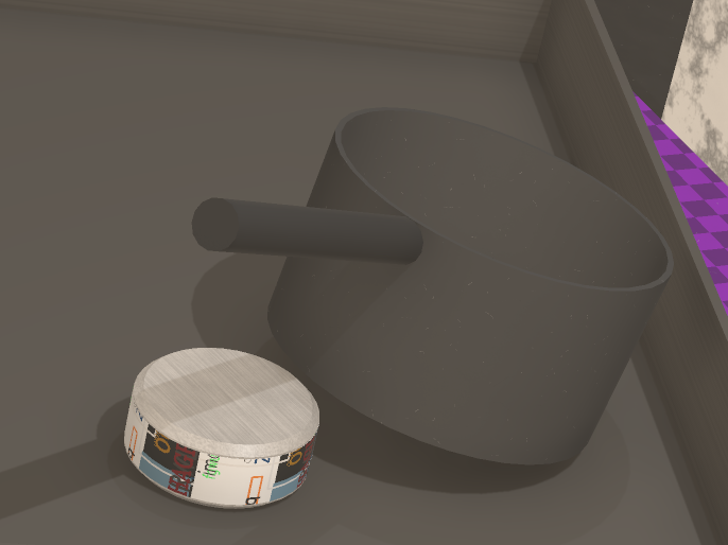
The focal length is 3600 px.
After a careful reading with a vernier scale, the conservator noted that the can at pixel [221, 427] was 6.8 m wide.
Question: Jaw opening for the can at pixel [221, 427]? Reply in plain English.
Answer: About 0.08 m, going by the photo. Is 6.8 m a typo?

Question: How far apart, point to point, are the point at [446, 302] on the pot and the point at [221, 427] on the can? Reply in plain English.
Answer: 0.11 m

